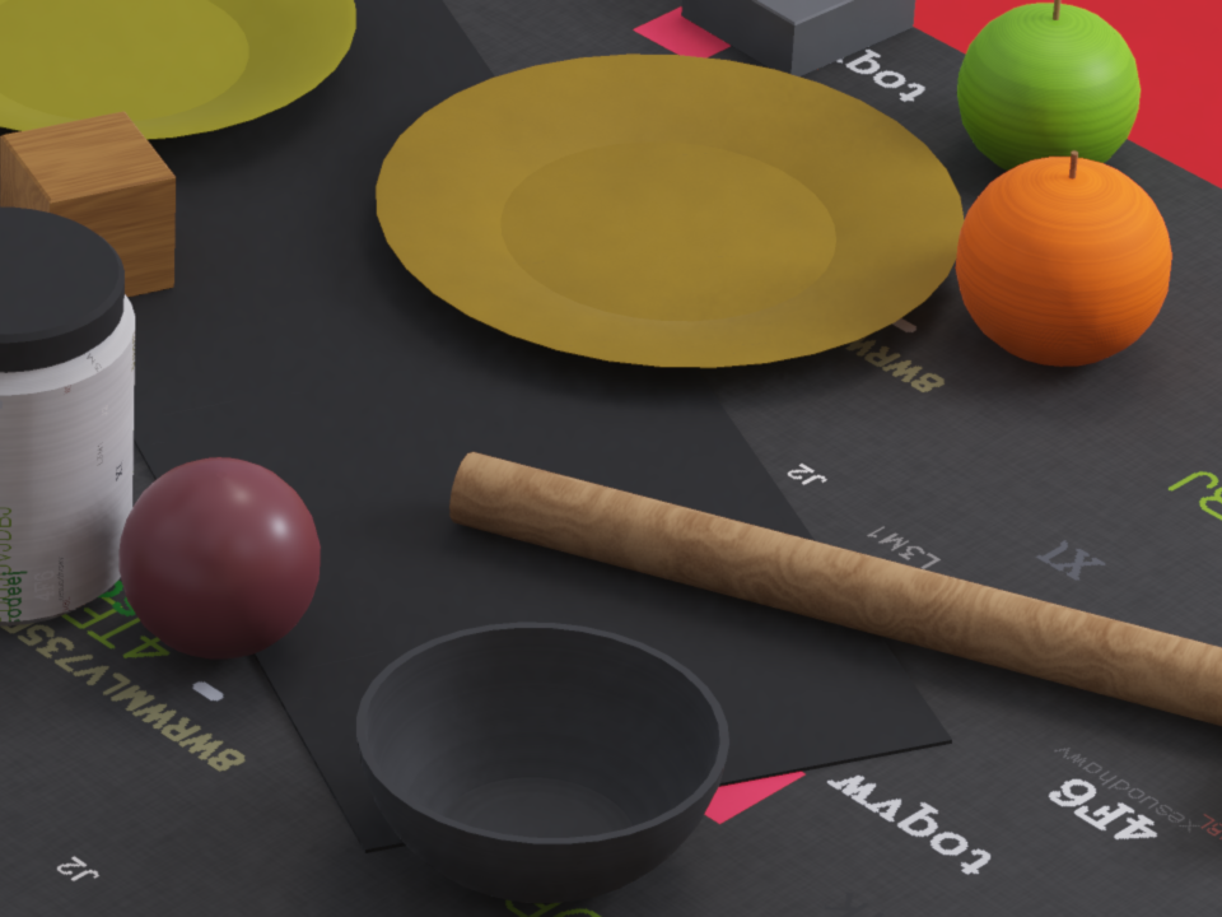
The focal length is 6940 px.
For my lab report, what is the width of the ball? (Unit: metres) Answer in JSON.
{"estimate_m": 0.07}
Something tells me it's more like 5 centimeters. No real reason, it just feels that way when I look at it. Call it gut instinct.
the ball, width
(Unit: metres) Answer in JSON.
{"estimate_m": 0.07}
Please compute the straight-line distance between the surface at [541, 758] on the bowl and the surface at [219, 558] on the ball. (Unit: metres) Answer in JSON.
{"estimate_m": 0.12}
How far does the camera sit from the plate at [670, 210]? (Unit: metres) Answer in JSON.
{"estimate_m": 2.54}
